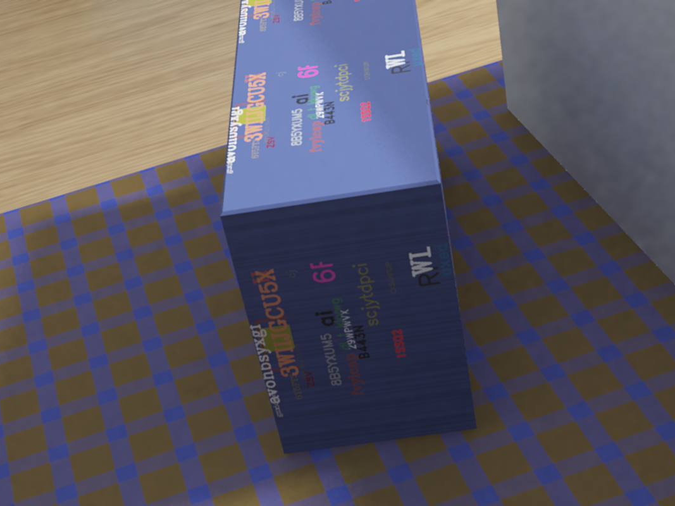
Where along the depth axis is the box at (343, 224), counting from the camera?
approximately 14in
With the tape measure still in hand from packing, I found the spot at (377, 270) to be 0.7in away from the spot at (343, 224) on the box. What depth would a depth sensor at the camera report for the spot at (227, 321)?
approximately 18.1in
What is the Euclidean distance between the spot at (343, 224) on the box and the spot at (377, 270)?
0.7in
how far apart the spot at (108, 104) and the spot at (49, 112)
approximately 3.5in
